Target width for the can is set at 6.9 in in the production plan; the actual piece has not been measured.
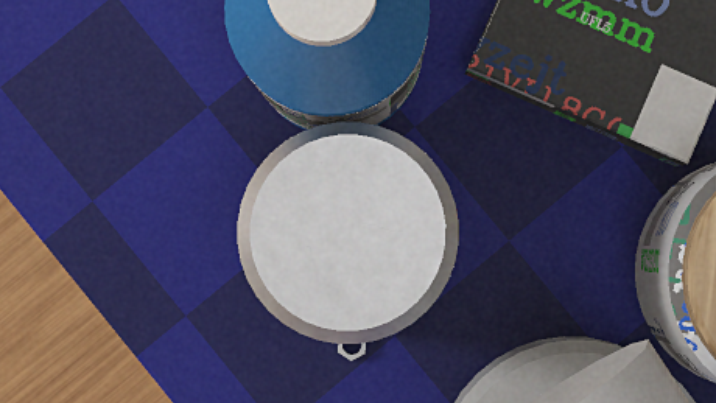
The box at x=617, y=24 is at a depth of 27.9 in.
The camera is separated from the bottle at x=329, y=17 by 21.7 in.
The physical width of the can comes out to 2.6 in.
